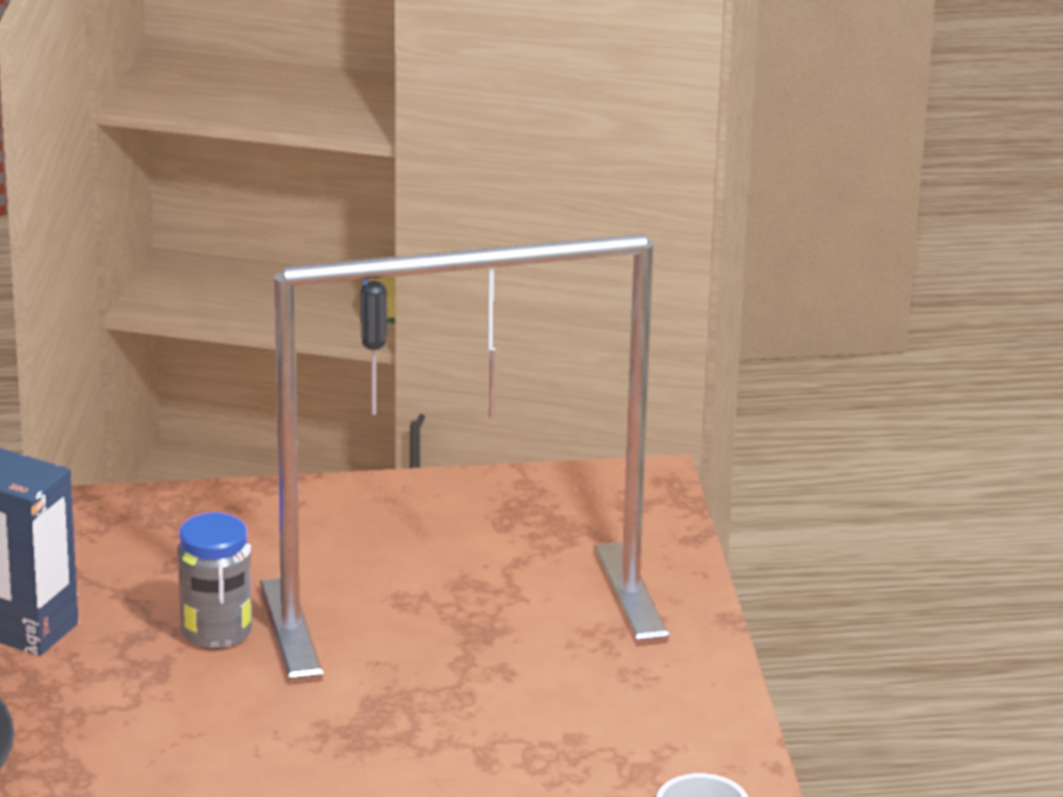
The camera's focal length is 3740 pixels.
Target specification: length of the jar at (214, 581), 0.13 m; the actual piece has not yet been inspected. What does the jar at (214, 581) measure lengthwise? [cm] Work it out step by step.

Depth ≈ 332.5 cm
Edges: (212, 513), (216, 649)
Size in pixels = √((216 − 212)² + (649 − 513)²) = 136 px
Actual size = depth × size in pixels / focal length = 332.5 × 136 / 3740 = 12.1 cm
